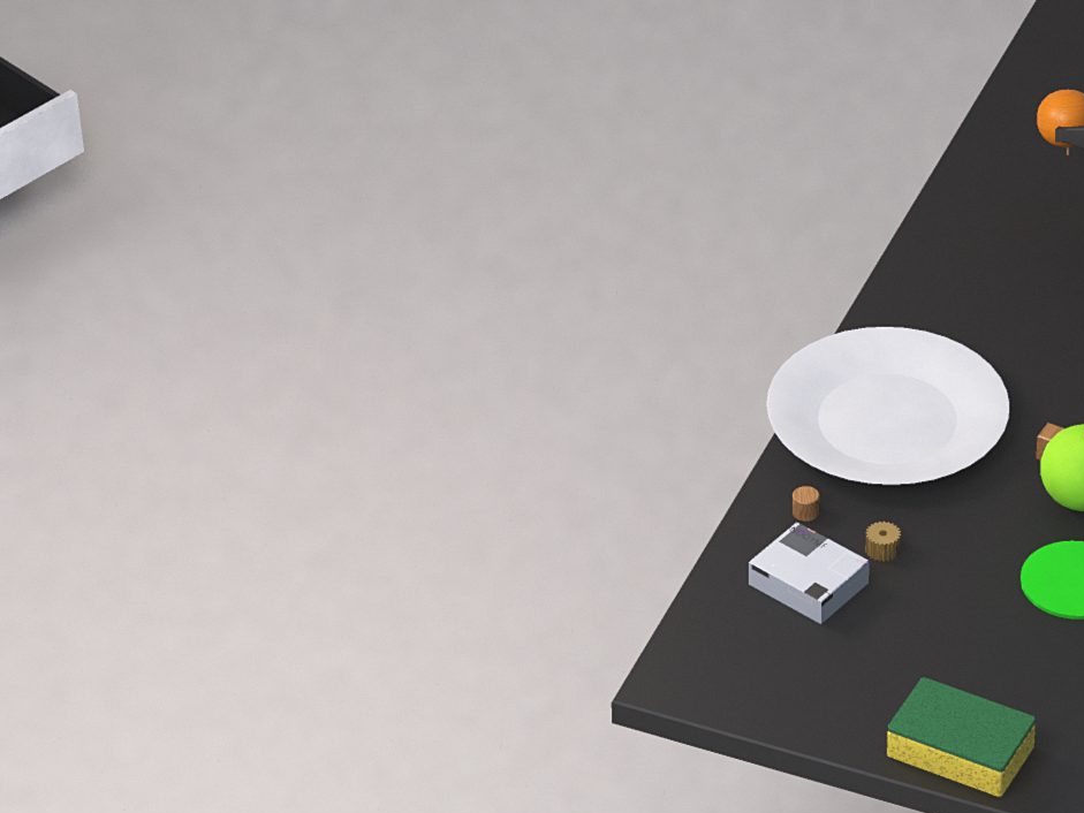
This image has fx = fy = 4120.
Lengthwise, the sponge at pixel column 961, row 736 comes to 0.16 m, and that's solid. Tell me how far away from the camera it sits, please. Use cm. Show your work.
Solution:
Real size ≈ 16.0 cm, as given
Endpoints: (896, 712), (1025, 760)
Apparent size = √((1025 − 896)² + (760 − 712)²) = 138 px
Depth = focal length × real size ÷ apparent size = 4120 × 16.0 ÷ 138 = 477.7 cm
